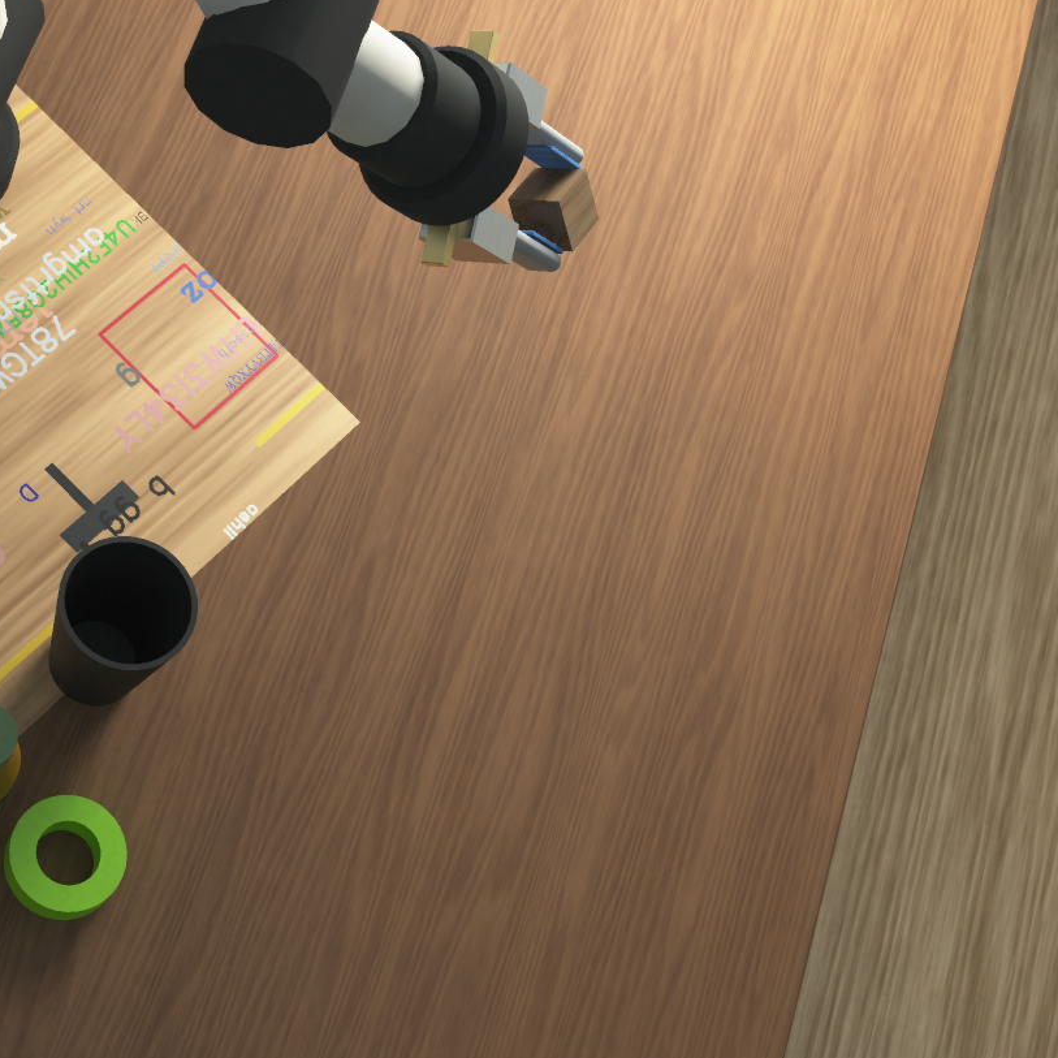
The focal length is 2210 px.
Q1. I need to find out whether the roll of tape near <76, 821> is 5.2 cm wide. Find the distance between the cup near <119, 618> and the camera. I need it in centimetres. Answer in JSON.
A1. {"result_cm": 113.8}

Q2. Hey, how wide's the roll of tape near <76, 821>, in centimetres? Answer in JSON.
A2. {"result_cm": 5.6}

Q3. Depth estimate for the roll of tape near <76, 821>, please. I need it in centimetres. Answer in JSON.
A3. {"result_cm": 108.7}

